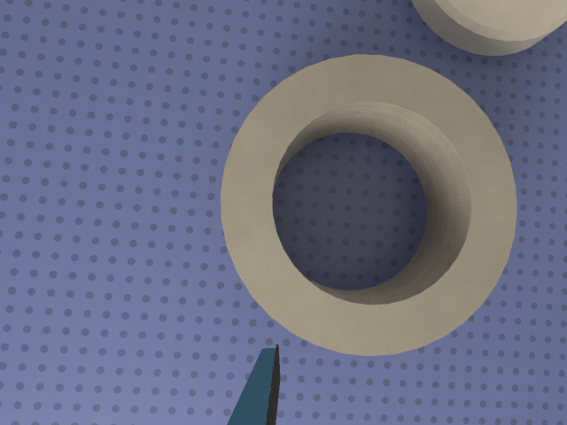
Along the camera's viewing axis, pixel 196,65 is 213 mm out.
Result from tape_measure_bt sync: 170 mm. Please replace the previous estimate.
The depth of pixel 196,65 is 170 mm.
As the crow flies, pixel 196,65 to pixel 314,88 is 59 mm.
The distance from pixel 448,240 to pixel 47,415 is 150 mm.
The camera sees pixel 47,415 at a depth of 160 mm.
